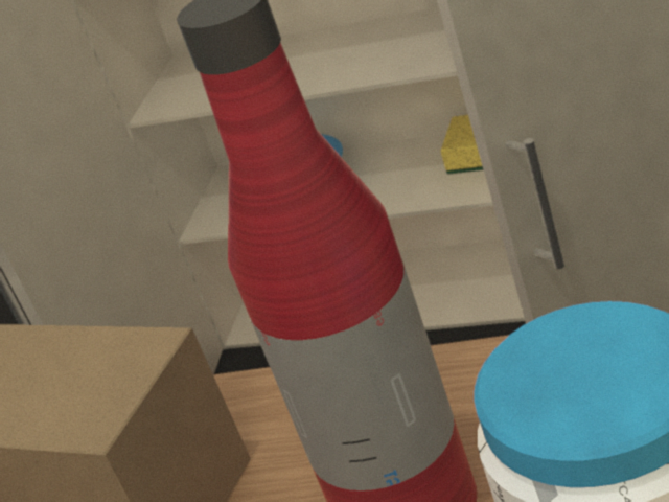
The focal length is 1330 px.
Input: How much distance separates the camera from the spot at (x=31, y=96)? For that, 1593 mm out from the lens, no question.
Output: 1593 mm
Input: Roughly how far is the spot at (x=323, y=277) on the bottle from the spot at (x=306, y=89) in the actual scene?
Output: roughly 1320 mm
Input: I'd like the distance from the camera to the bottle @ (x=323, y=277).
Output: roughly 452 mm
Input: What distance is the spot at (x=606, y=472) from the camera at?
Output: roughly 381 mm
